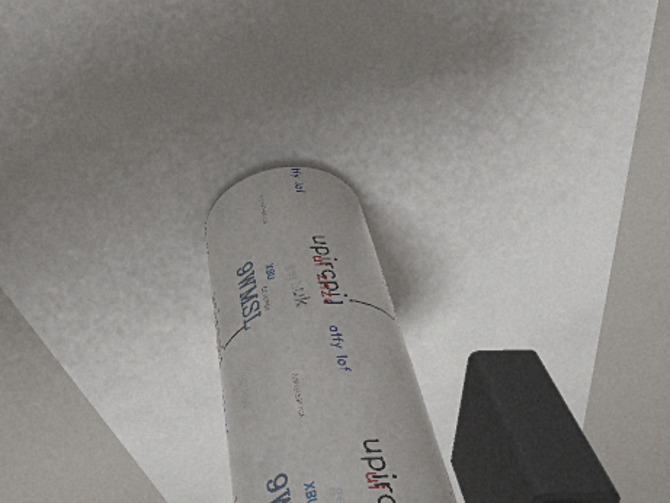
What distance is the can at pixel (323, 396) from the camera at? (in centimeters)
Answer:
Roughly 17.4 cm
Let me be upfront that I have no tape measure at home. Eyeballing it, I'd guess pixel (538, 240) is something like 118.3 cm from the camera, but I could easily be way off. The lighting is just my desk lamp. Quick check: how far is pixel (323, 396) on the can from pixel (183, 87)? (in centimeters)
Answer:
Roughly 9.5 cm
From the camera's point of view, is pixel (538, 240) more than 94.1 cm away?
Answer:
No
